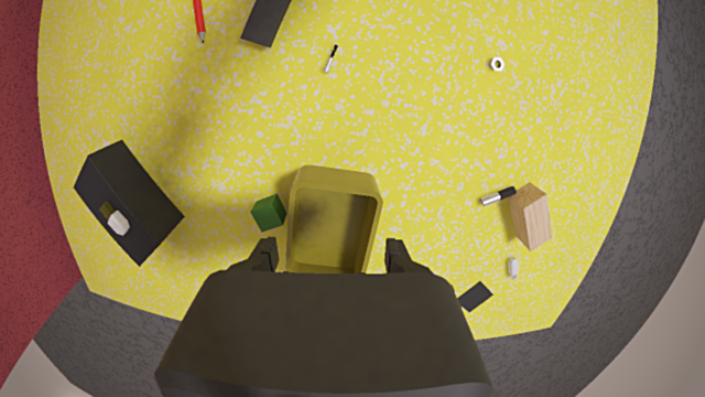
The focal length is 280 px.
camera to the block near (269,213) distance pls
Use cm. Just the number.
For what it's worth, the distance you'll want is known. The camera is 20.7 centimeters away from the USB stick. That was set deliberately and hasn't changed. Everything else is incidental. 25.2
